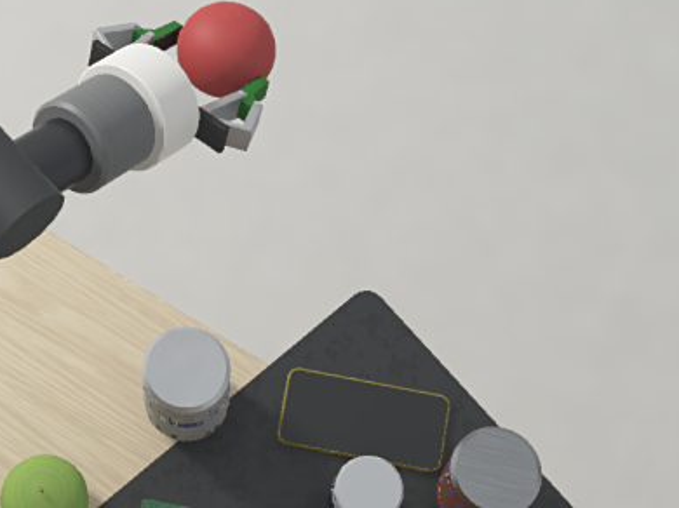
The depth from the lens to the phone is 1.78 m.
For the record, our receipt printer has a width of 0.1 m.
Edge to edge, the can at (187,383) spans 0.07 m.
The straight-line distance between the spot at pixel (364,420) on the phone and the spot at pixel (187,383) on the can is 0.18 m.
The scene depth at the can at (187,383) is 1.69 m.
